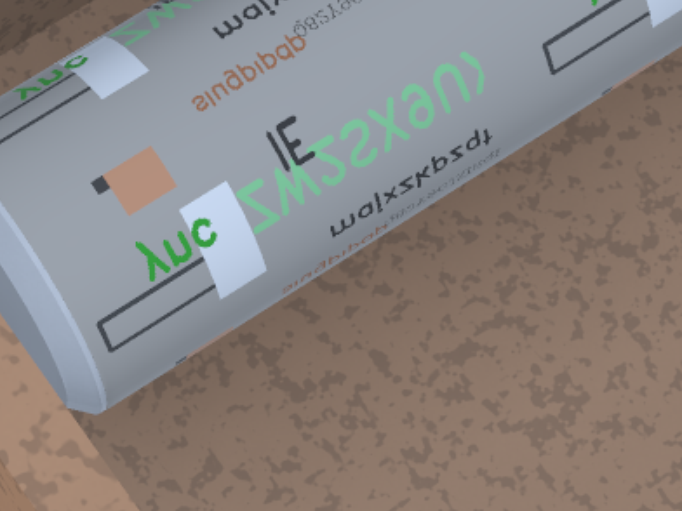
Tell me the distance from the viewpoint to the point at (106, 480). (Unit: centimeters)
31.7 centimeters

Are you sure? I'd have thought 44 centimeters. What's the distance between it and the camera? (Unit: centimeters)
31.7 centimeters

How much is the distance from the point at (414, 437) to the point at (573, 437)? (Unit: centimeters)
2.7 centimeters

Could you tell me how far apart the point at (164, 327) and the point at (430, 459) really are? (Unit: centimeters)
5.8 centimeters

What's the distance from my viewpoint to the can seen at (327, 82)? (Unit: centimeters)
52 centimeters

